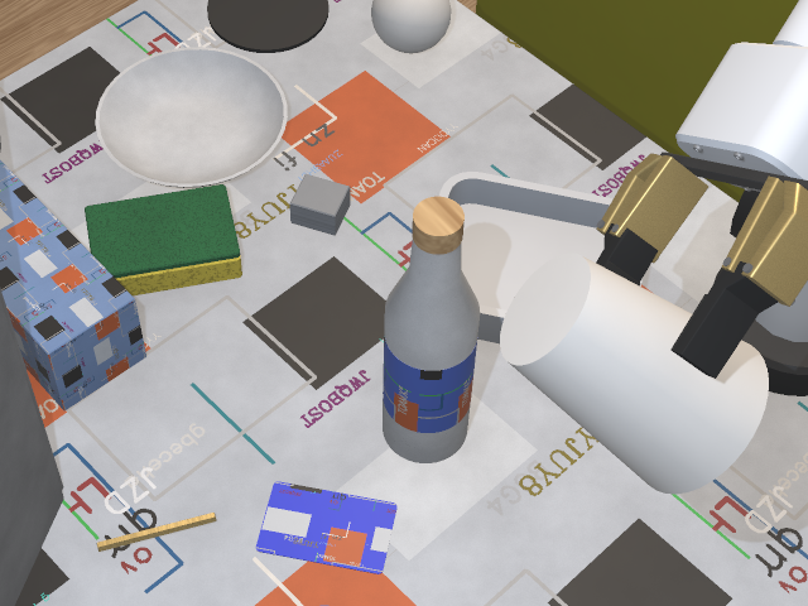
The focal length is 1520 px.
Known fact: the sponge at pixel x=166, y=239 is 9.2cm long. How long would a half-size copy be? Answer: 4.6cm
